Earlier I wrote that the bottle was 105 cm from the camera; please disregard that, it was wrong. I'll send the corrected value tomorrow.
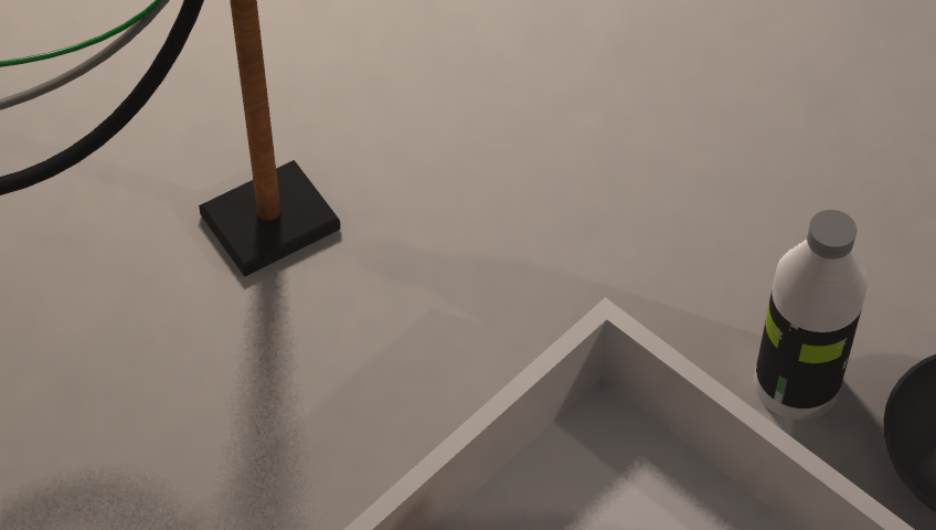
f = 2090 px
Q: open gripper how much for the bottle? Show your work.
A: Depth ≈ 138.6 cm
Edge pixels: (770, 303), (856, 325)
Size in pixels = √((856 − 770)² + (325 − 303)²) = 89 px
Real size = depth × size in pixels ÷ focal length = 138.6 × 89 ÷ 2090 = 5.9 cm
